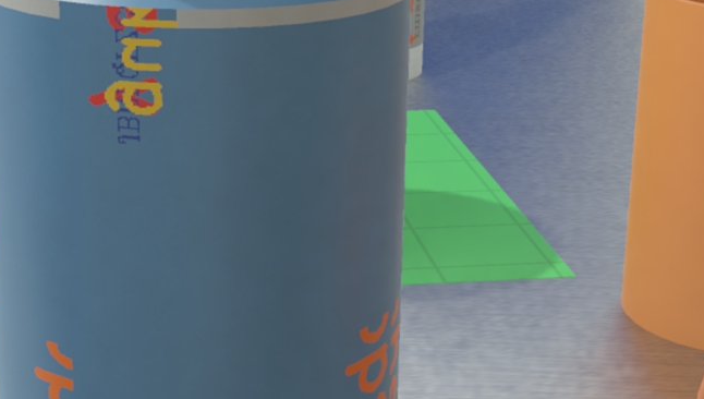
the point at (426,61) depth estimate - 79.2cm
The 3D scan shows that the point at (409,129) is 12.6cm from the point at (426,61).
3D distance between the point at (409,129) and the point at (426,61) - 12.6cm
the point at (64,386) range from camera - 29cm
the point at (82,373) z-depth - 28.7cm
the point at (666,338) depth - 46.8cm
